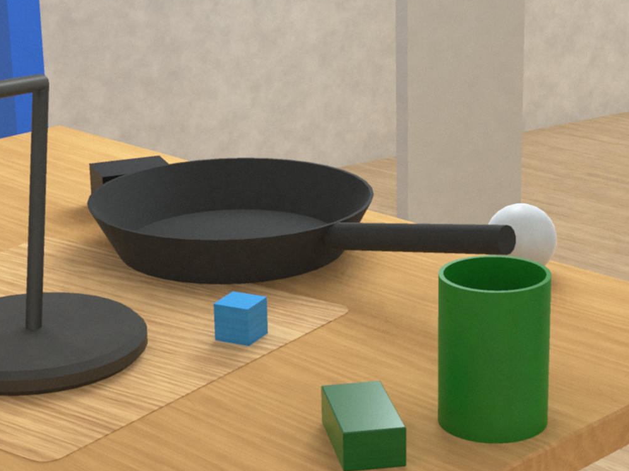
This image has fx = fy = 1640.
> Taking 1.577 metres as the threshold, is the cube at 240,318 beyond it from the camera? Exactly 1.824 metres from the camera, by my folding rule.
Yep.
